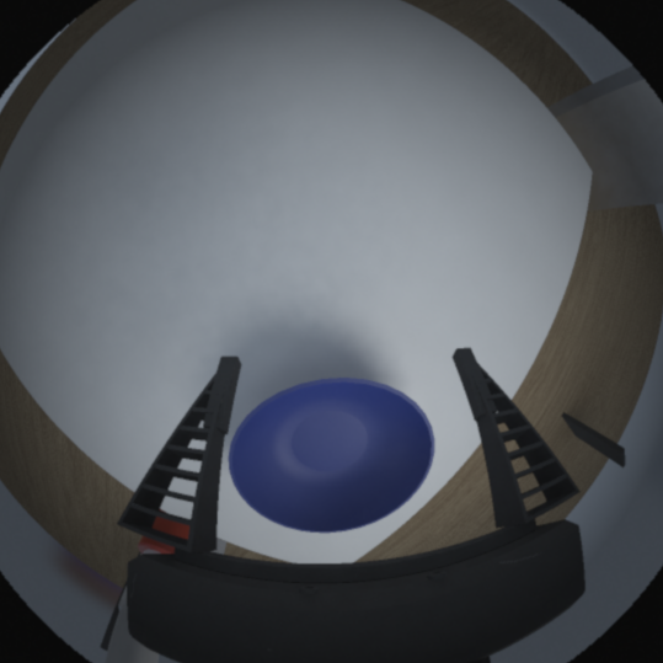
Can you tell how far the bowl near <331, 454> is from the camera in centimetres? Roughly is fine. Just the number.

21

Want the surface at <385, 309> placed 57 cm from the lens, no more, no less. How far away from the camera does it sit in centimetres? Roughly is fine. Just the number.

20

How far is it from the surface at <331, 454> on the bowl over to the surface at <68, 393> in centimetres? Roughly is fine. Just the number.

31

